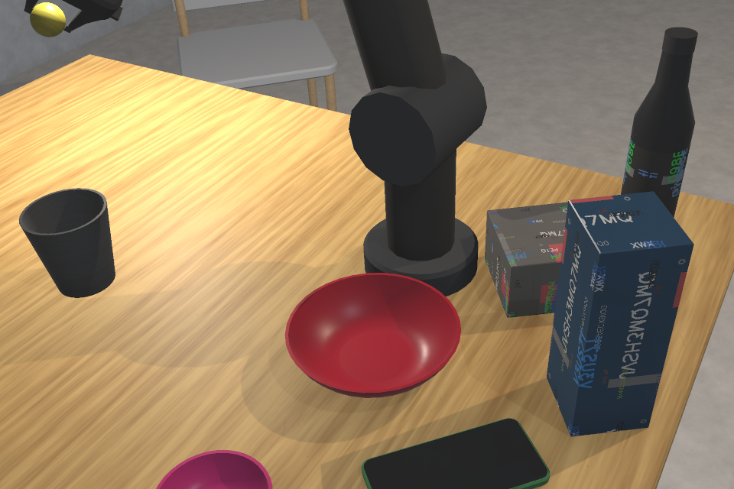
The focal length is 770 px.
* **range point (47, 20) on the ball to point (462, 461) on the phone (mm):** 748
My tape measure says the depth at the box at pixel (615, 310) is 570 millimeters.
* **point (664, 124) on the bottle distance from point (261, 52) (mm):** 1688
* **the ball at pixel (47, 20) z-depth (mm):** 977
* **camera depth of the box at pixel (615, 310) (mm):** 570
